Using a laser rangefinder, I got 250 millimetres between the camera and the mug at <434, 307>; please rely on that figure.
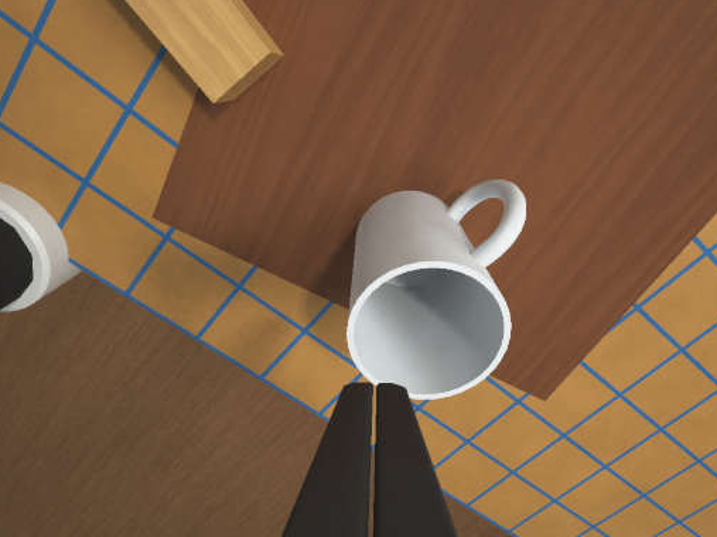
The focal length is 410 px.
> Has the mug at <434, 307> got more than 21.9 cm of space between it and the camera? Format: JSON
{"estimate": true}
